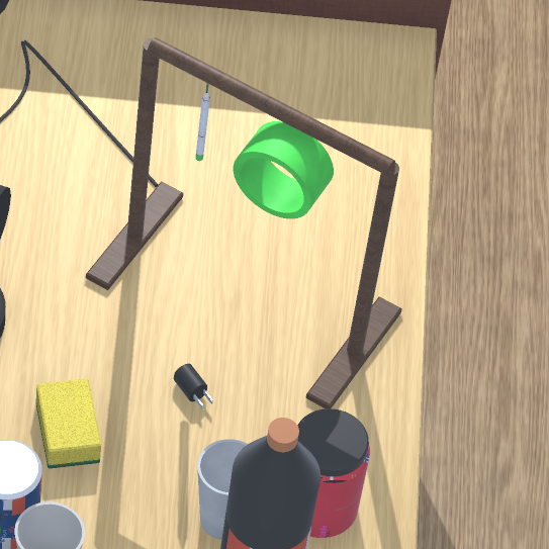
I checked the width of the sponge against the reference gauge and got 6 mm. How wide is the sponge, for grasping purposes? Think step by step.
6 mm can't be right, so I'll go by the picture.
Depth ≈ 334.8 cm
Endpoints: (40, 428), (95, 418)
Apparent span = sqrt((95 - 40)^2 + (428 - 418)^2) = 56 px
Focal length ≈ 3110 px
Actual span = depth * apparent span / focal length = 334.8 * 56 / 3110 = 6.0 cm
